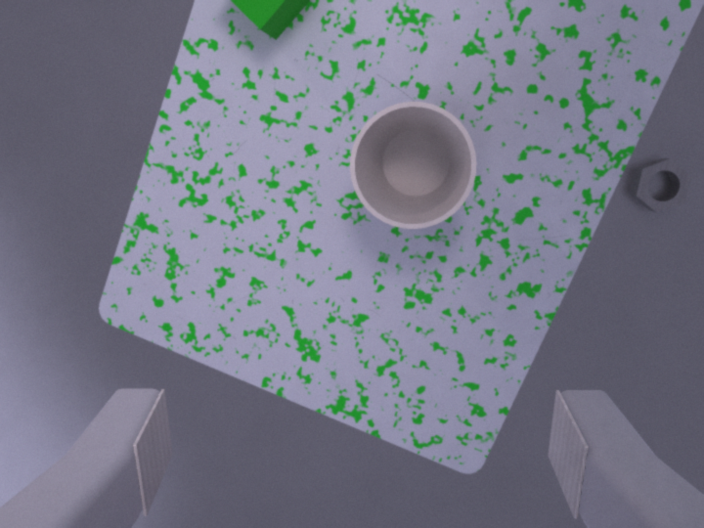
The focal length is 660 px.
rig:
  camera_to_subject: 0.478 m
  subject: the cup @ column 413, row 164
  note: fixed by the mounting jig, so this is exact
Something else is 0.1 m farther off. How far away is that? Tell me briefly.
It works out to 0.578 m.

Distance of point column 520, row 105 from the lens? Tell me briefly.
Depth: 0.466 m.

